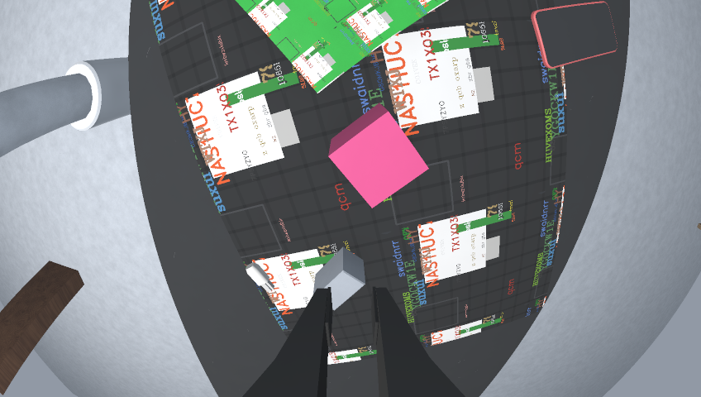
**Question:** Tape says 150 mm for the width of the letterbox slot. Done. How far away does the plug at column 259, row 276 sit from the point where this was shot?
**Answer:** 354 mm, roughly.

